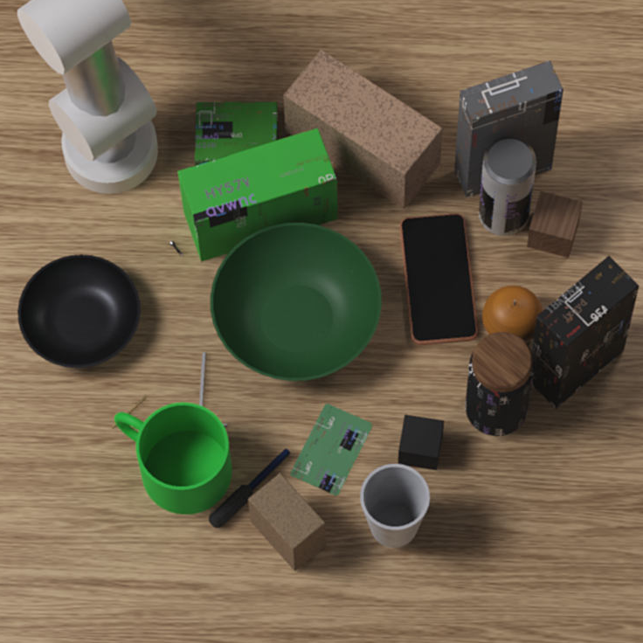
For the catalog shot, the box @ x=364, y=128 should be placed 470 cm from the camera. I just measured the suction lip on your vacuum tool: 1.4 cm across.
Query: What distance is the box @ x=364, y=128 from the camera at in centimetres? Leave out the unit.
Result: 284
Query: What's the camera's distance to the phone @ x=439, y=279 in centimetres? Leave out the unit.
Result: 286
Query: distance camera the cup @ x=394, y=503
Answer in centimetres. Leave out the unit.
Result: 277
